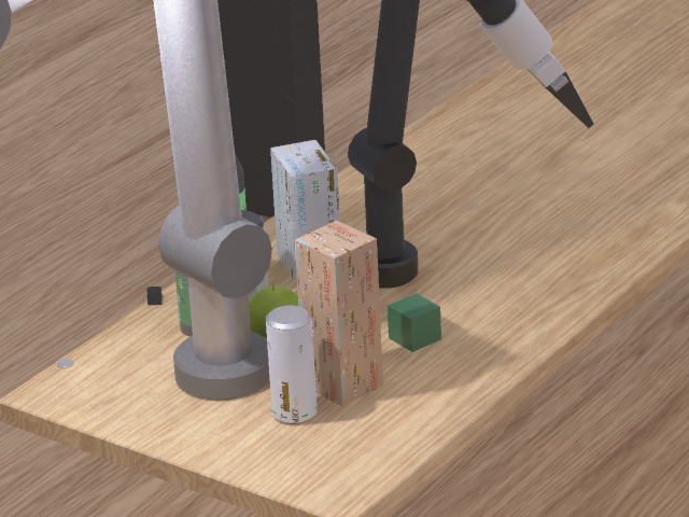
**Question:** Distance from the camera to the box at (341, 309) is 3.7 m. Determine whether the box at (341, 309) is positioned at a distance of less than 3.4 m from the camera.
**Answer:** No.

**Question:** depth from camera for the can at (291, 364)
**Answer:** About 3.7 m.

